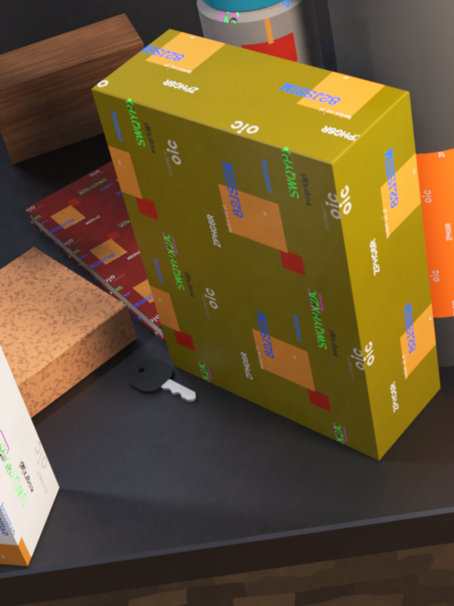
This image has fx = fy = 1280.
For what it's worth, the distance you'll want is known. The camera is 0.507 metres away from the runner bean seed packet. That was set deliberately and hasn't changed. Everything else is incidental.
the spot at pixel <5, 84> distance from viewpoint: 0.969 metres
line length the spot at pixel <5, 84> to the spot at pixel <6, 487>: 0.395 metres
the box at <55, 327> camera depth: 0.805 metres
